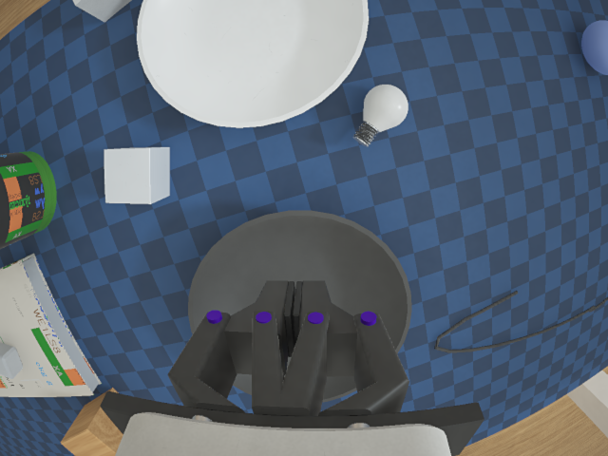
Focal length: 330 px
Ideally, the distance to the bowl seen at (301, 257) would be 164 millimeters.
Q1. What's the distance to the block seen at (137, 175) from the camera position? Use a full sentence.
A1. The depth of the block seen at (137, 175) is 172 millimeters.

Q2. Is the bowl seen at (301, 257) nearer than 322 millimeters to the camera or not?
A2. yes

